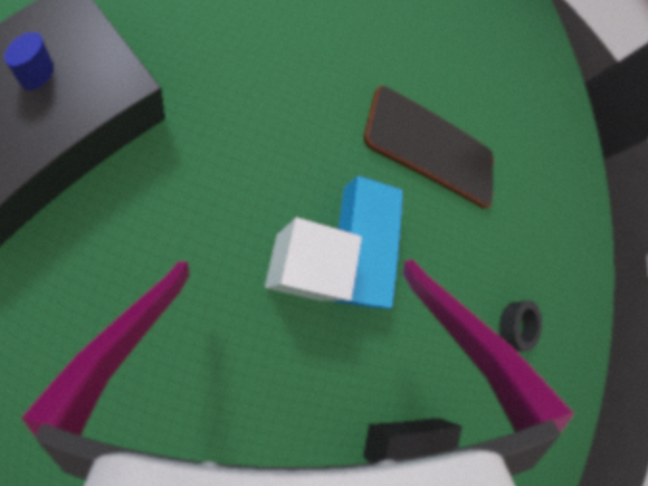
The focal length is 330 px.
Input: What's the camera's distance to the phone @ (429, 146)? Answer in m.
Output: The distance between the lens and the phone @ (429, 146) is 0.268 meters.
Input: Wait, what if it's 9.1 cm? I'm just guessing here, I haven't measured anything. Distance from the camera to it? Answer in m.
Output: The phone @ (429, 146) has a depth from the camera of 0.268 meters.
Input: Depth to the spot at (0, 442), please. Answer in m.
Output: The range from the camera to the spot at (0, 442) is 0.119 meters.
